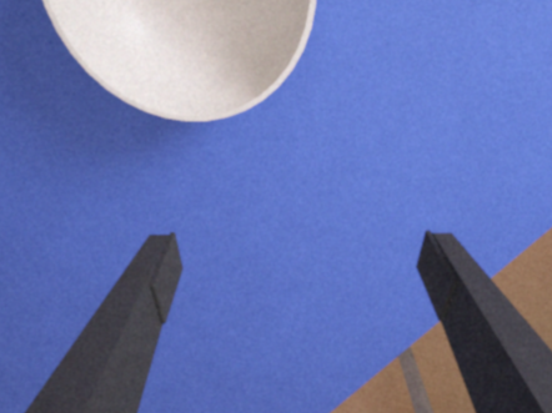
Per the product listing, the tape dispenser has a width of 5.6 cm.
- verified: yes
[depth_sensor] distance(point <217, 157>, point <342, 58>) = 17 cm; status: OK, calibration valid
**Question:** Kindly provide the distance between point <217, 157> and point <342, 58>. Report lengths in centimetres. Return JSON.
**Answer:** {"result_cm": 17}

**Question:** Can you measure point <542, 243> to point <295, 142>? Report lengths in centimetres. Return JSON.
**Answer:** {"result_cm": 230.6}

